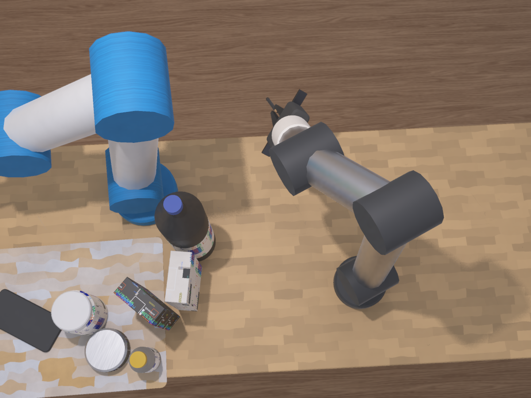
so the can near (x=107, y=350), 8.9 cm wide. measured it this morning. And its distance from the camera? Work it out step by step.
Actual size ≈ 8.9 cm (from the question)
Endpoints: (84, 350), (129, 350)
Size in pixels = 129 - 84 = 45 px
Focal length ≈ 590 px
Depth = focal length * actual size / size in pixels = 590 * 8.9 / 45 = 116.7 cm
